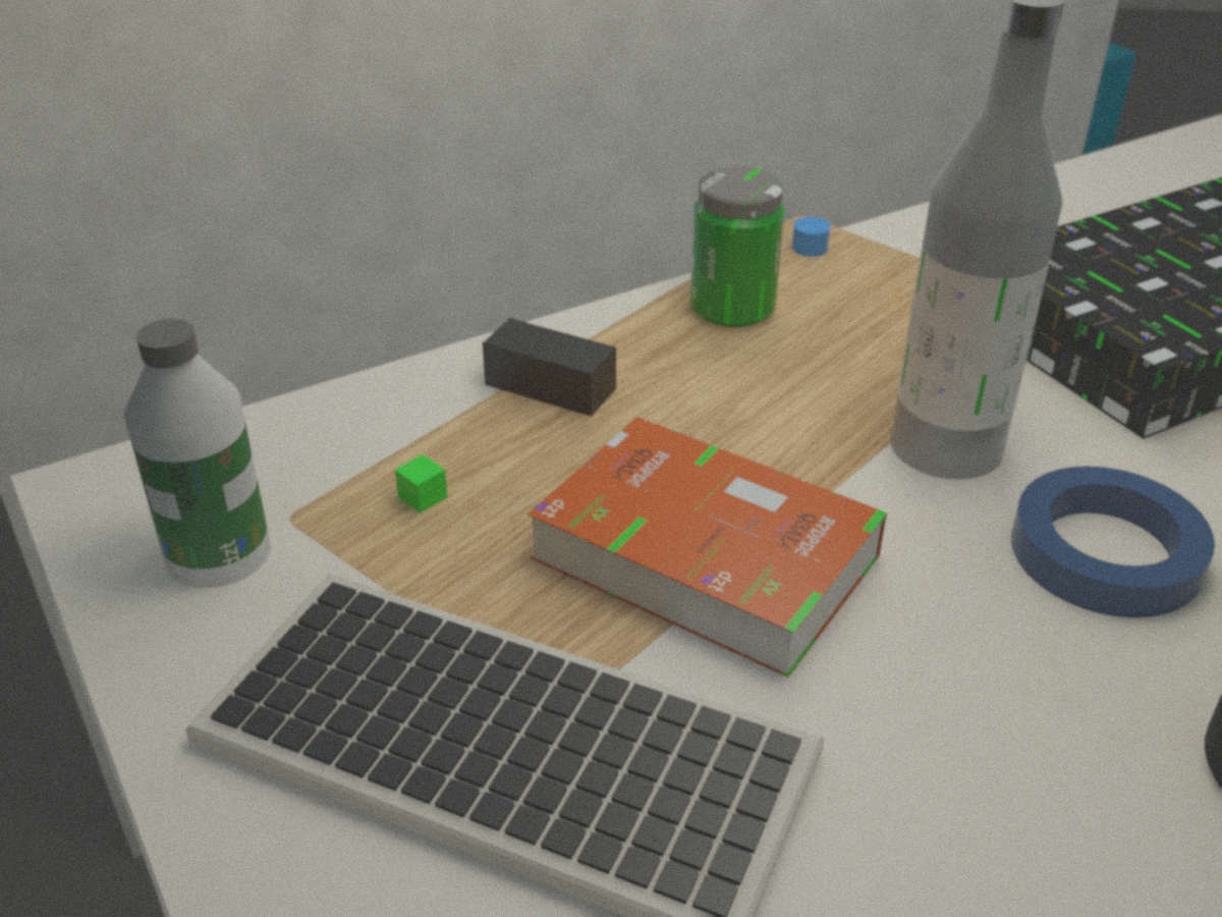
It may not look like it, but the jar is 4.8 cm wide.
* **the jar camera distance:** 69.5 cm.
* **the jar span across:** 4.8 cm.
